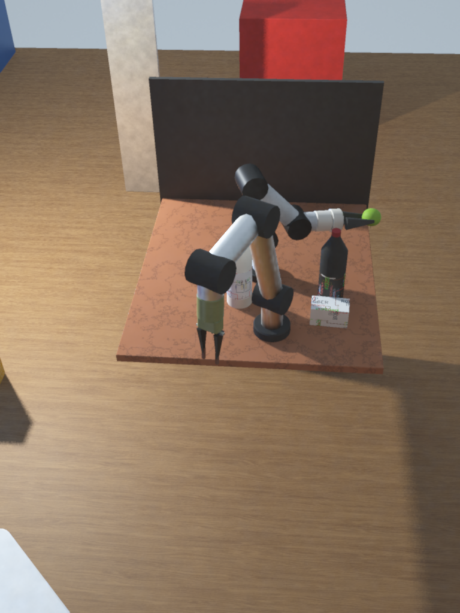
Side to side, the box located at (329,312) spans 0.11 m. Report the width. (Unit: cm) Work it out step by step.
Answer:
Actual size = 11.0 cm, as given
So the width is 11.0 cm.
